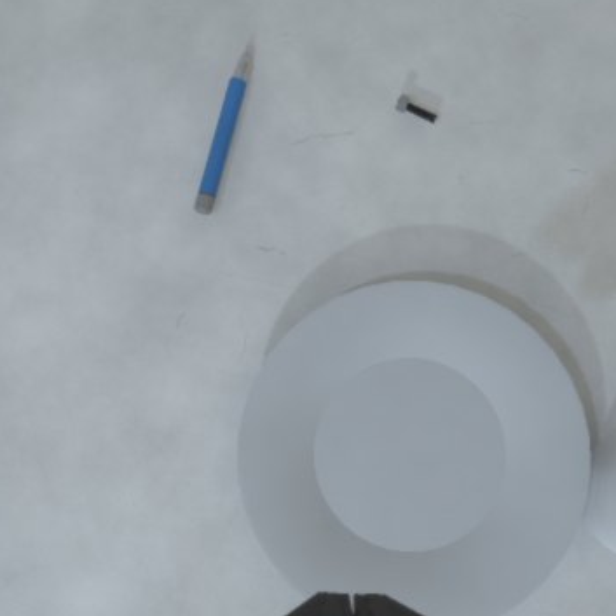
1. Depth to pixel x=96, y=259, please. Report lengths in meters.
0.346 meters
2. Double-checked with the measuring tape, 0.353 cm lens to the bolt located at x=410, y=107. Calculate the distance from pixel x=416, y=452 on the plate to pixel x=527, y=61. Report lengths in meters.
0.209 meters
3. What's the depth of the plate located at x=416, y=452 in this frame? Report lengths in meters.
0.329 meters
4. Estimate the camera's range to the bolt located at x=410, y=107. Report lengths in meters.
About 0.353 meters, going by the photo. Is 0.353 cm a typo?
